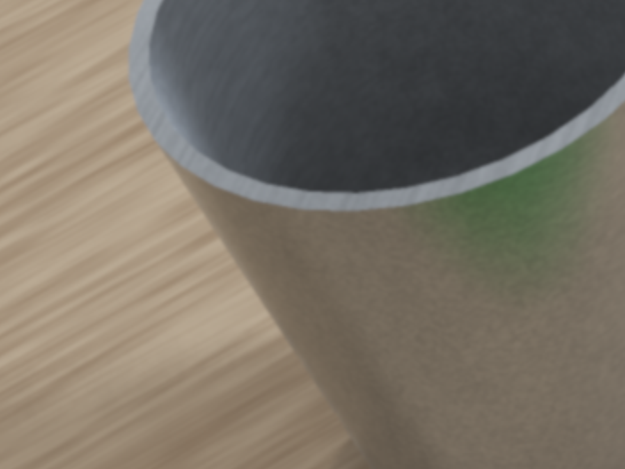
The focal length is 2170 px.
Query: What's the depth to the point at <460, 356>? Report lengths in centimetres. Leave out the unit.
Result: 29.8
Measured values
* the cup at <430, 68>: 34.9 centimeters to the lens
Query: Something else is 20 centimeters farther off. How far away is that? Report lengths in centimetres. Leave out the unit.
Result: 54.9
